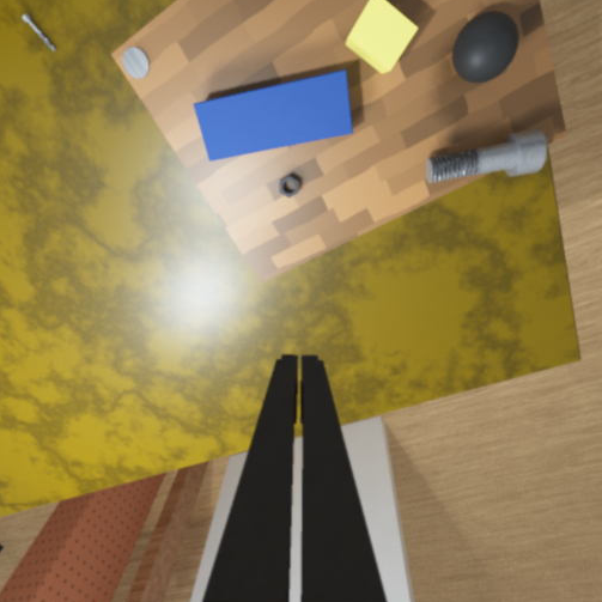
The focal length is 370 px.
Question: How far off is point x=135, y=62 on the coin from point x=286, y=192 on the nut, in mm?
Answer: 149

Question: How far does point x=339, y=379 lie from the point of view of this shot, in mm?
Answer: 426

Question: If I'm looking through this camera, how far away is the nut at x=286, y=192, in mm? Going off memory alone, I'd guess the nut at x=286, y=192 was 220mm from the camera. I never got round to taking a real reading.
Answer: 318

